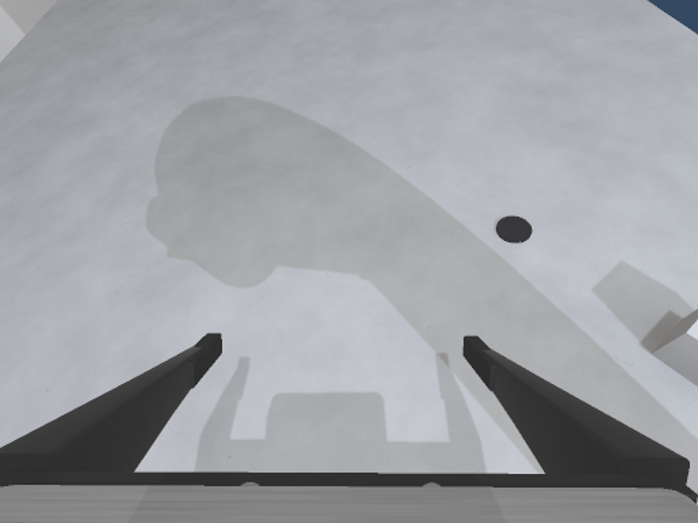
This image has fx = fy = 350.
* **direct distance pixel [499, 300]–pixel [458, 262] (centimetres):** 3.7
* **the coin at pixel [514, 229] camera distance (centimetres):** 24.4
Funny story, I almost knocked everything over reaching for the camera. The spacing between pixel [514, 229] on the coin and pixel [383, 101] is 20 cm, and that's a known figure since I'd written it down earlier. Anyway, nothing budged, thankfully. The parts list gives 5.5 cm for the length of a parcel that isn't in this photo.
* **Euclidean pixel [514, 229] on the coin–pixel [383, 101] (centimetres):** 20
